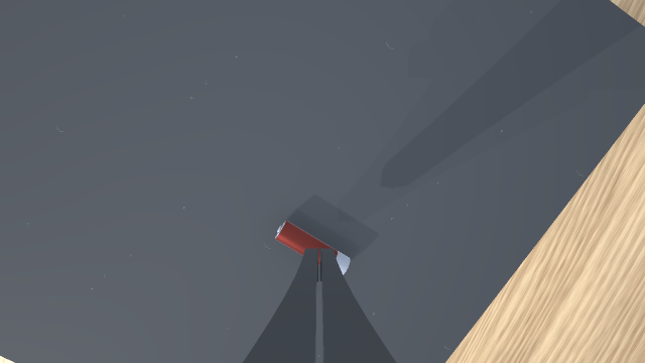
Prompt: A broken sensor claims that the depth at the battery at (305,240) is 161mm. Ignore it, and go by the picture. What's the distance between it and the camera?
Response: 193mm

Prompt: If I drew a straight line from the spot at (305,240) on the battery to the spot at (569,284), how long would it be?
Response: 192mm

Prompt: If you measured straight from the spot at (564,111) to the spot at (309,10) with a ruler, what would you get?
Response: 172mm

